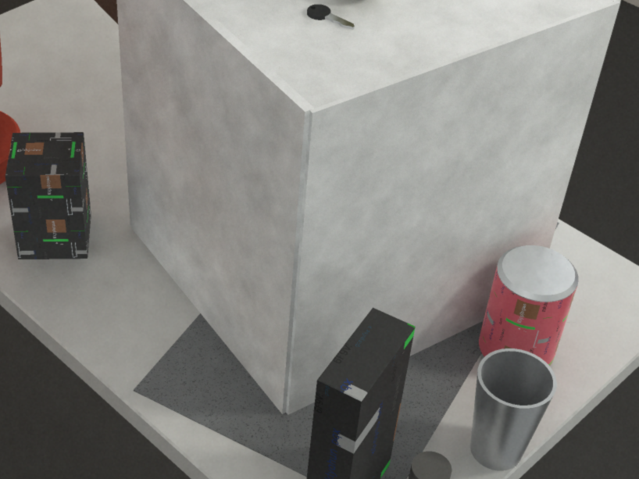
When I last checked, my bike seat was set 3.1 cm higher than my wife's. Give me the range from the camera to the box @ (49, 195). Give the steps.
True size: about 13.3 cm
Opposite edges: (46, 132), (50, 259)
Size in the image = sqrt((50 - 46)^2 + (259 - 132)^2) = 127 px
Focal length: about 1130 px
Depth = focal length * true size / size in the image = 1130 * 13.3 / 127 = 118.3 cm
